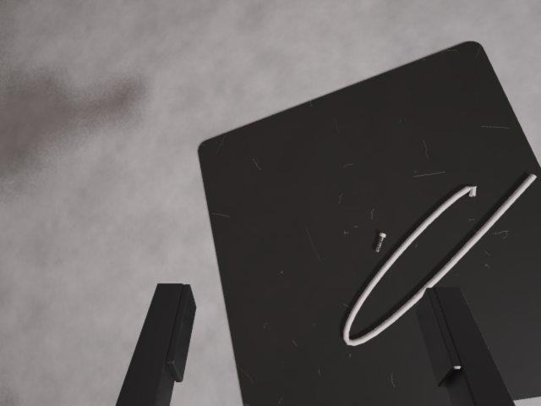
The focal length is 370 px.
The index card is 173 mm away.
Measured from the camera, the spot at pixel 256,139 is 475 mm away.
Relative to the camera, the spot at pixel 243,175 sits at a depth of 470 mm.
